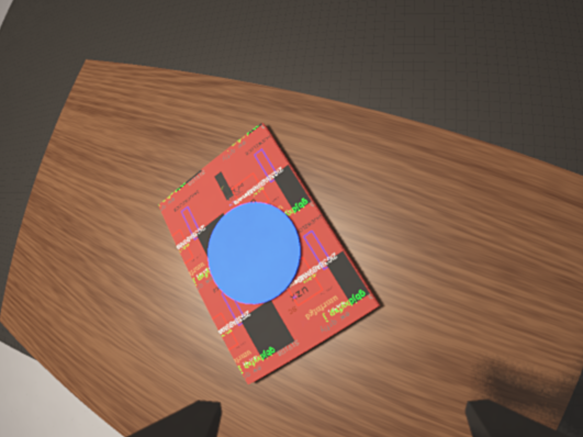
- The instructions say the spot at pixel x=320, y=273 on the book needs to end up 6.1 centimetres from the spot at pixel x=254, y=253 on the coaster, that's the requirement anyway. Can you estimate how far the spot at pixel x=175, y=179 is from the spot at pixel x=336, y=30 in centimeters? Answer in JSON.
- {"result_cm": 22.6}
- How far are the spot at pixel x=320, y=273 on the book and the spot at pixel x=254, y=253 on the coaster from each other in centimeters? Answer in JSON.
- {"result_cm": 6.2}
